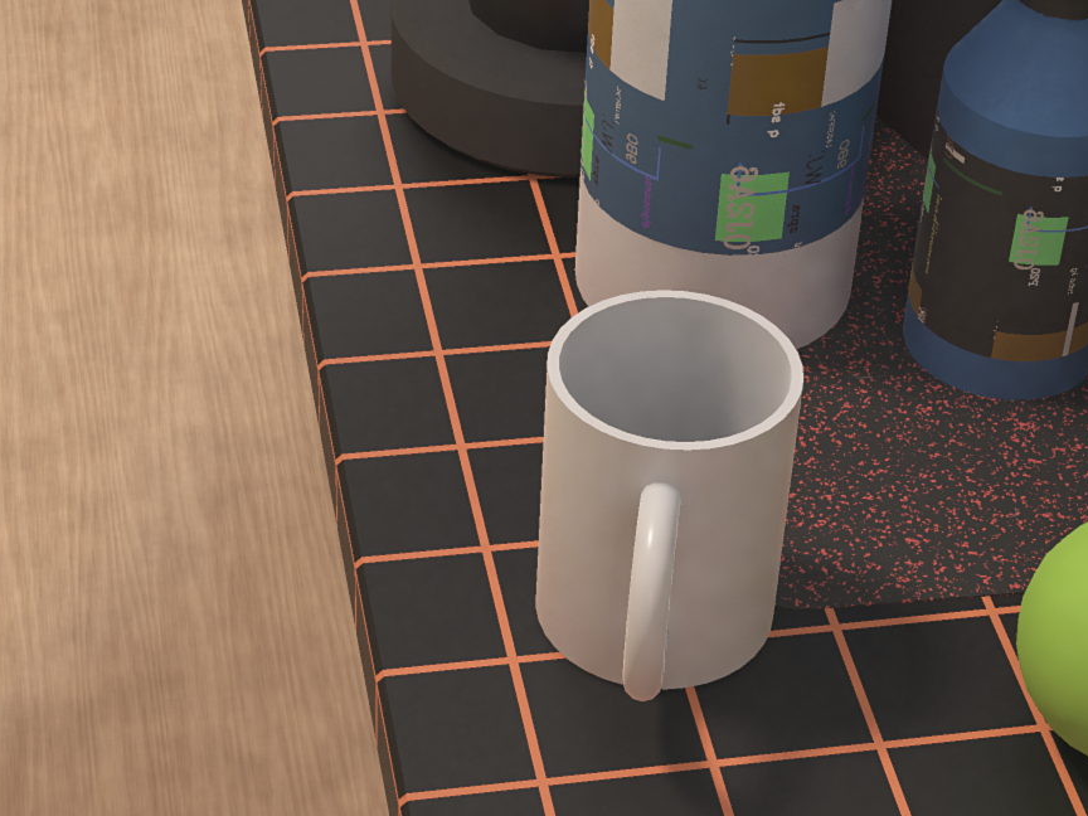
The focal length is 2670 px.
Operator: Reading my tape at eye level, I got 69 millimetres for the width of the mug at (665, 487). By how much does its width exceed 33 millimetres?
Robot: 36 millimetres
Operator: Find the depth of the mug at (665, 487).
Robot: 717 millimetres
